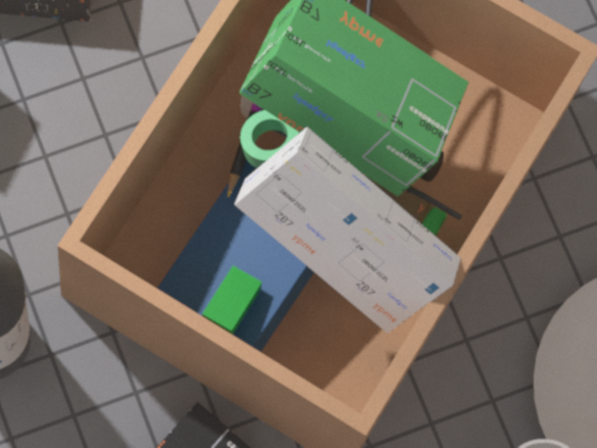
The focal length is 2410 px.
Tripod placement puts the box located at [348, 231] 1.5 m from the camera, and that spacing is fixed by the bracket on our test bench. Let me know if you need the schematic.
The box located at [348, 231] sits 1.5 m from the camera.
